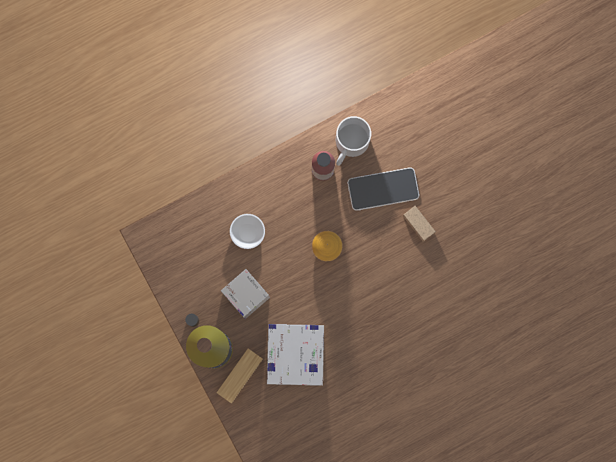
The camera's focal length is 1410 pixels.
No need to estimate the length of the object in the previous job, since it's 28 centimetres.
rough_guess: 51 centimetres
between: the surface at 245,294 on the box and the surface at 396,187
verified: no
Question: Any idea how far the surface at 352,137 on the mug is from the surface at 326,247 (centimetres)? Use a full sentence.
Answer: In the real scene, the surface at 352,137 on the mug and the surface at 326,247 are separated by 28 centimetres, point to point.

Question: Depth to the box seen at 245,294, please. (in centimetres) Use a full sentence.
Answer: Measured from the camera, the box seen at 245,294 is 315 centimetres away.

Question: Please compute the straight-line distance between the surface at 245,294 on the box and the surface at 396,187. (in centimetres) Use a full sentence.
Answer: A string stretched from the surface at 245,294 on the box to the surface at 396,187 would measure 43 centimetres.

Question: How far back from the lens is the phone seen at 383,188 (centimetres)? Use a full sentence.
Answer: Seen from the camera, the phone seen at 383,188 lies at a depth of 326 centimetres.

